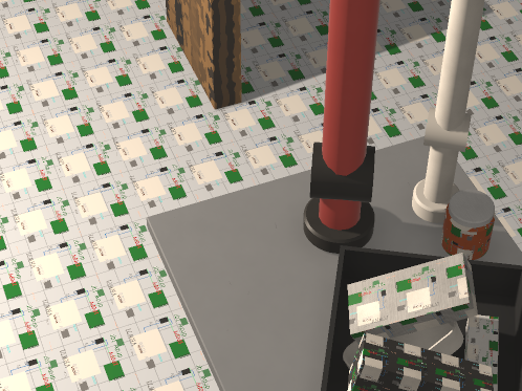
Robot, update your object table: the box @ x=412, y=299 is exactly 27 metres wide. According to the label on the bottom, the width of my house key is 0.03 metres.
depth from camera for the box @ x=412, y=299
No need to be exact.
I'd say 1.8 metres.
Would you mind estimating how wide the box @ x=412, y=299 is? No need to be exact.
27 metres can't be right. It looks like about 0.1 metres.
